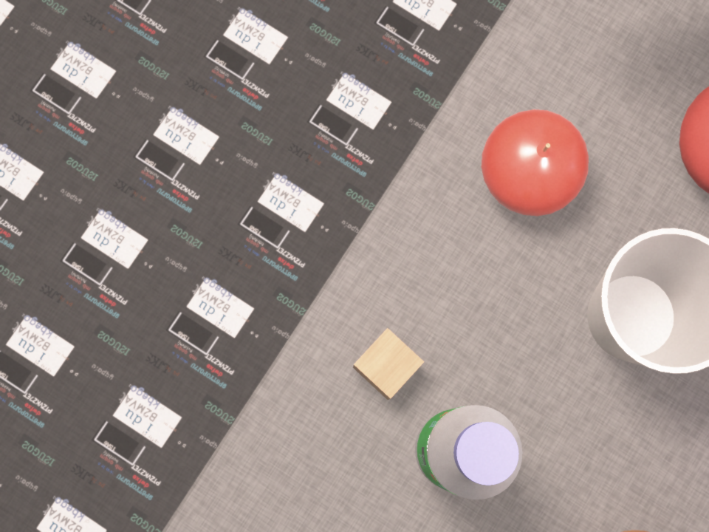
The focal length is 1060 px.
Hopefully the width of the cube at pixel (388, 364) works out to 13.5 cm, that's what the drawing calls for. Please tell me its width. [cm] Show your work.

Depth ≈ 62.4 cm
Opposite edges: (369, 347), (405, 380)
Span in pixels = √((405 − 369)² + (380 − 347)²) = 49 px
Actual span = depth × span in pixels / focal length = 62.4 × 49 / 1060 = 2.9 cm
